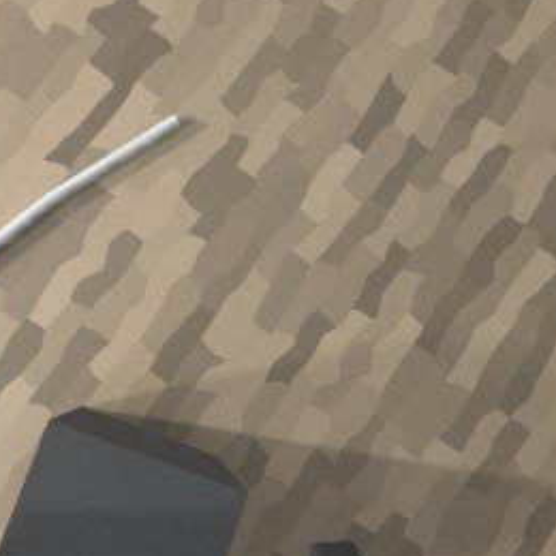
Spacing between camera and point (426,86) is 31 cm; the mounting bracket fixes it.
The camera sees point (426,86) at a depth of 31 cm.
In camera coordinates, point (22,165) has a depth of 25.9 cm.
